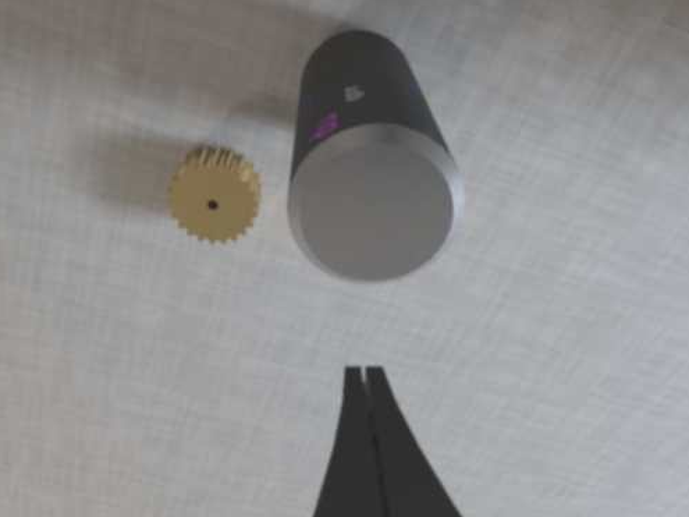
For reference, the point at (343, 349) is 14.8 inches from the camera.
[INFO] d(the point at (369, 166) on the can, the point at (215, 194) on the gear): 5.6 inches
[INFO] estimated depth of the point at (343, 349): 14.8 inches
